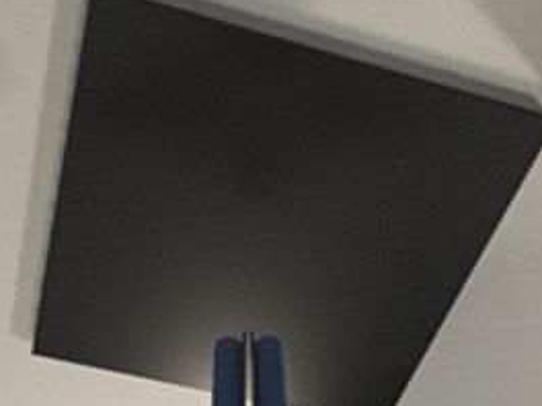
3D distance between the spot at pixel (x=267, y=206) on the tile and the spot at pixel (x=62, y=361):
3 in.
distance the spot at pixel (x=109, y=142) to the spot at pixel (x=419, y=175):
2.7 in.
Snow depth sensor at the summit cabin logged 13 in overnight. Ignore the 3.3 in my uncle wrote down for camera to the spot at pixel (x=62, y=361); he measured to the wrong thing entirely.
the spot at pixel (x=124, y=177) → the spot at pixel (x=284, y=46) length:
1.8 in.
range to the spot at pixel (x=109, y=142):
5.6 in.
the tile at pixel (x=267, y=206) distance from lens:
6 in.
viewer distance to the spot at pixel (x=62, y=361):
7.2 in.
